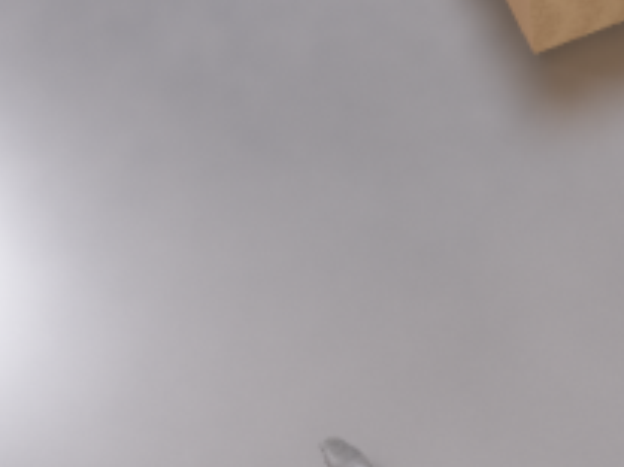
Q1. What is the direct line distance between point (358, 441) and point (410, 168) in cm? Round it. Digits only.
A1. 6

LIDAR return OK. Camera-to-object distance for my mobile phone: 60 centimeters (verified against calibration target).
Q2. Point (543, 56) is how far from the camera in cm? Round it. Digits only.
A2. 22

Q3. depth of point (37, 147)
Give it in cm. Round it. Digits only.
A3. 25

